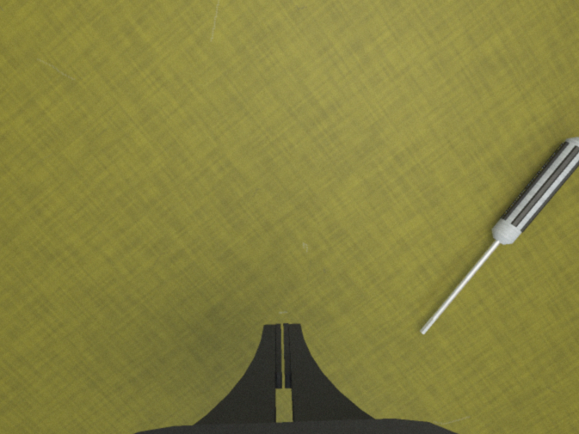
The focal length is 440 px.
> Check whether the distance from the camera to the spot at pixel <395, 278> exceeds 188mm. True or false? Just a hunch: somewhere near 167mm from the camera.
true
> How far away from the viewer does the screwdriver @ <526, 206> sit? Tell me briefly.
The distance between the lens and the screwdriver @ <526, 206> is 212mm.
